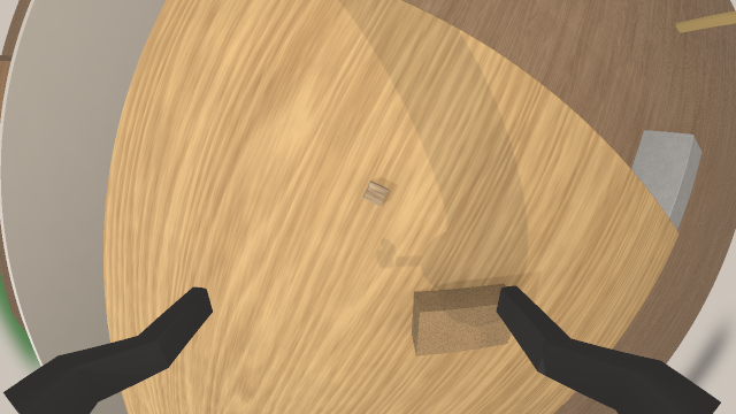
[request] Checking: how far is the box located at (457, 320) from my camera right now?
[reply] The box located at (457, 320) has a depth from the camera of 320 millimeters.
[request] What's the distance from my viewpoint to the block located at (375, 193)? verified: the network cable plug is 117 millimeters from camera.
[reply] The camera sees the block located at (375, 193) at a depth of 322 millimeters.
